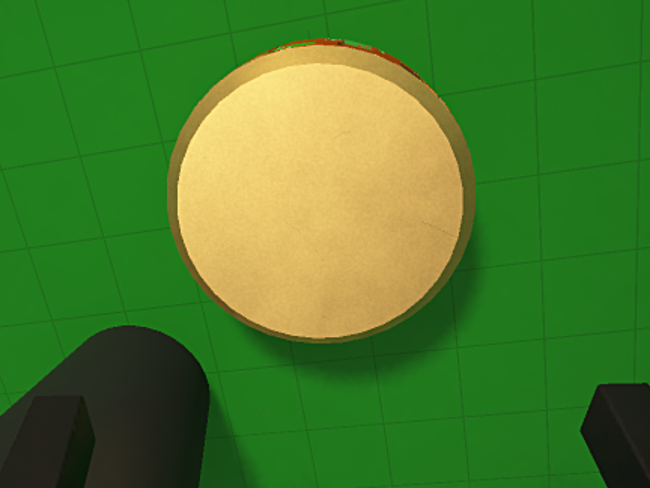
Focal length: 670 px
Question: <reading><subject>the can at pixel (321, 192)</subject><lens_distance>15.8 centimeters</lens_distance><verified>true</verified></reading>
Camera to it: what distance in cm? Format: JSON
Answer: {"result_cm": 15.8}

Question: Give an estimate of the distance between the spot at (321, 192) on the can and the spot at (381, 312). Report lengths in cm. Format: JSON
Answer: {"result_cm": 3.5}

